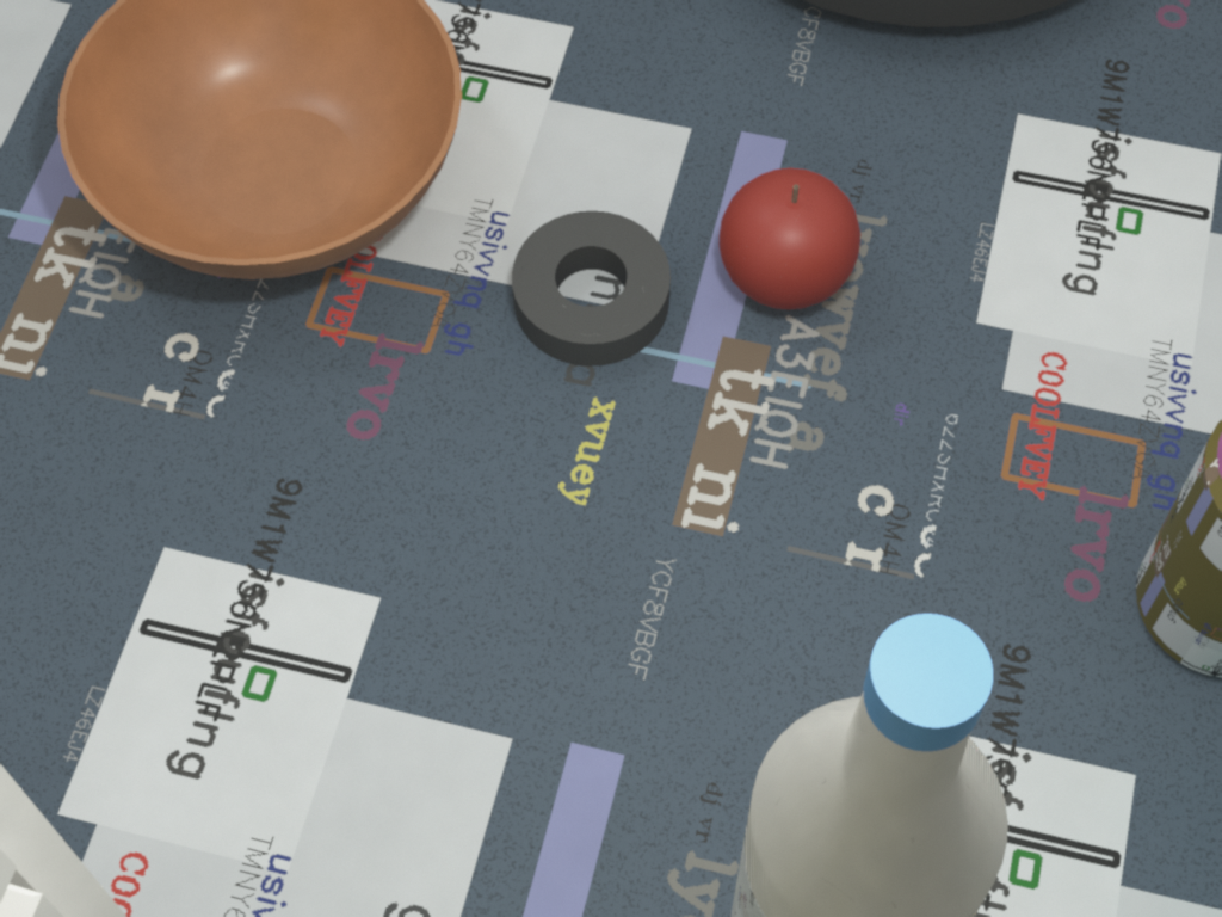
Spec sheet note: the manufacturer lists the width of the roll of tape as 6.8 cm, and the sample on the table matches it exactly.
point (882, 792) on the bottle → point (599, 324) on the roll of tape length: 37 cm.
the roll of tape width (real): 6.8 cm.
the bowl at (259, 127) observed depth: 91.7 cm.
